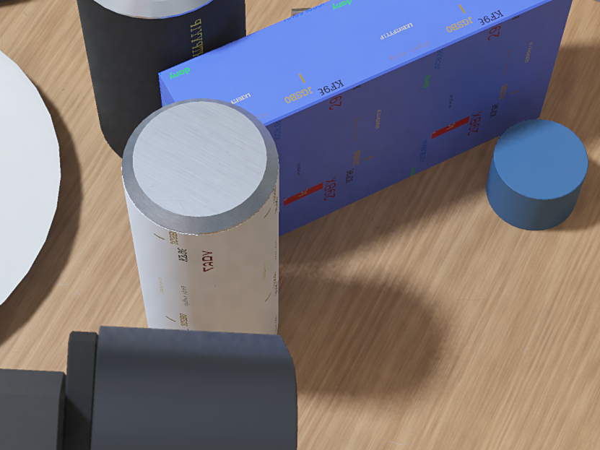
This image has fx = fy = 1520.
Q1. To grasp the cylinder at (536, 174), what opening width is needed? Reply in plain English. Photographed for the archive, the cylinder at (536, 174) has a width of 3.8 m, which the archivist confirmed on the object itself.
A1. About 3.8 centimetres, going by the photo. Is 3.8 m a typo?

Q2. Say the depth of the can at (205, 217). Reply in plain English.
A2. The depth is 50 centimetres.

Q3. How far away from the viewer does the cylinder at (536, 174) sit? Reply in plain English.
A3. It's roughly 62.9 centimetres from the lens.

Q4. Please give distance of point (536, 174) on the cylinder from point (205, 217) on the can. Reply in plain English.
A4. Straight line: 18.6 centimetres.

